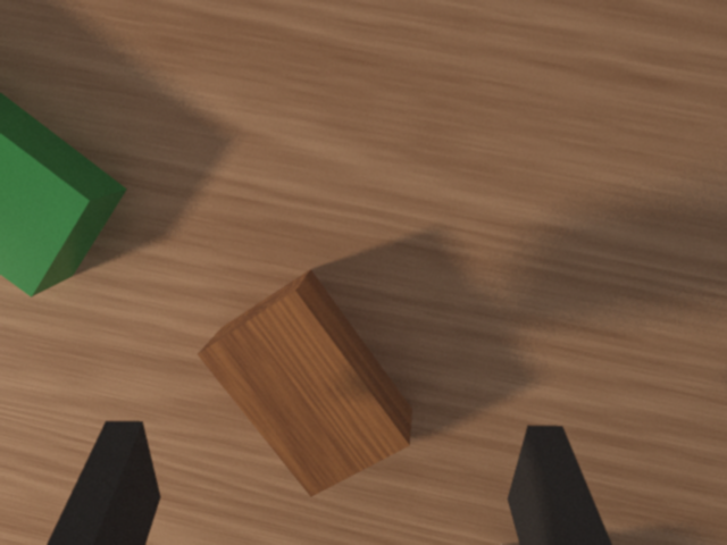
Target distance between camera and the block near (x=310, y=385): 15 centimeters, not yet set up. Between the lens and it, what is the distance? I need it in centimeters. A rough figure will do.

13 centimeters

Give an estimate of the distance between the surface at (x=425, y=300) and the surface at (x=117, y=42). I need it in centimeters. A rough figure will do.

9 centimeters

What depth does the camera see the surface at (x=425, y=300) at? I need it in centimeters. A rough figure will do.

14 centimeters

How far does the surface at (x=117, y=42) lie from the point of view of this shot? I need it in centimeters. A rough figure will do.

13 centimeters

